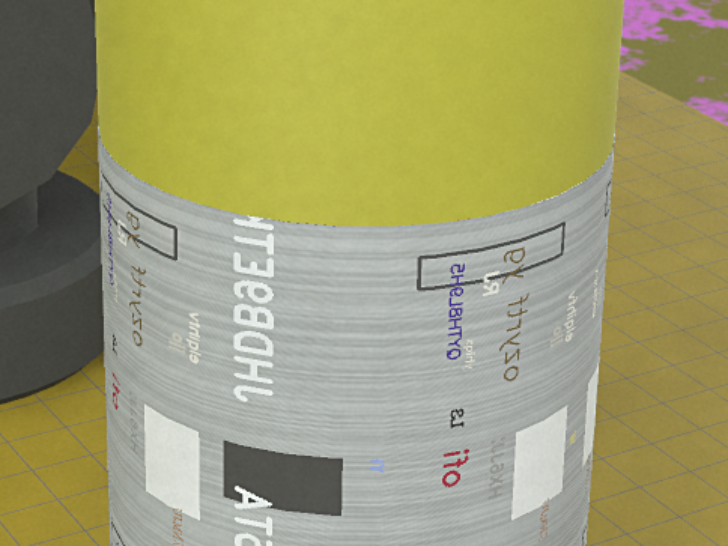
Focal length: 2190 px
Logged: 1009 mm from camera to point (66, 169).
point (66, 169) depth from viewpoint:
1009 mm.
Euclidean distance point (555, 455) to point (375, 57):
113 mm.
